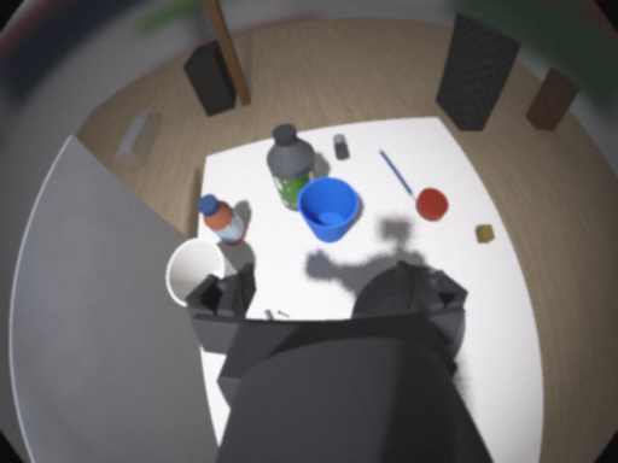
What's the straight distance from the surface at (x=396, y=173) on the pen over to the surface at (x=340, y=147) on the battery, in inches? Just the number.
4.3
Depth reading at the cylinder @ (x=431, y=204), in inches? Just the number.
13
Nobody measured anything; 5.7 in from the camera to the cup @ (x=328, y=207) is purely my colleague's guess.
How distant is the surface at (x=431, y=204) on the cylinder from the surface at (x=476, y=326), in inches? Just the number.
8.2
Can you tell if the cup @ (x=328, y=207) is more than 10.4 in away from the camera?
yes
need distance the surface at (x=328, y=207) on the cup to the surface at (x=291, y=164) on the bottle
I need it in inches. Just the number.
4.1
